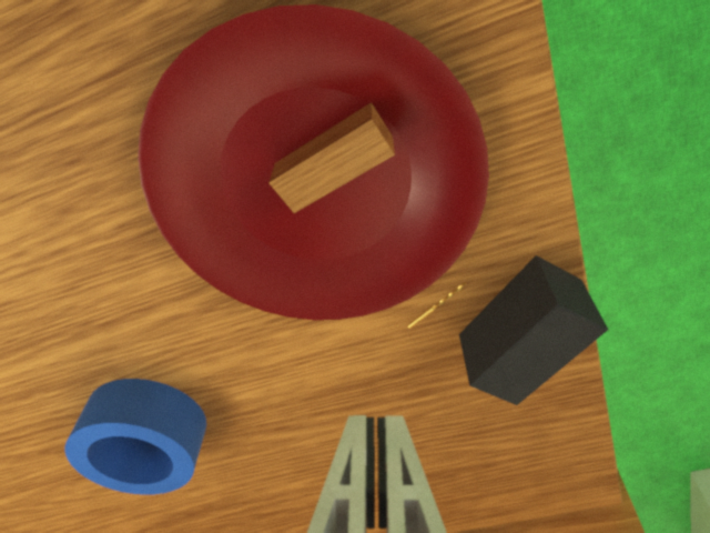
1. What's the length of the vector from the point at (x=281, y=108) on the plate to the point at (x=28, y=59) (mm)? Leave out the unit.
149
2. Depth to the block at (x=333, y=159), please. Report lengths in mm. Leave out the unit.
305
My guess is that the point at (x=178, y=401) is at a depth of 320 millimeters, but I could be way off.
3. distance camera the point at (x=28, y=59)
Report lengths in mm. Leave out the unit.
303
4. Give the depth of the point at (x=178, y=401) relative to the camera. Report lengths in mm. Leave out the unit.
474
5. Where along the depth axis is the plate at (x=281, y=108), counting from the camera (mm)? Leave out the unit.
315
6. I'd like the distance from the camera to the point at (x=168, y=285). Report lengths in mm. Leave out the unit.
406
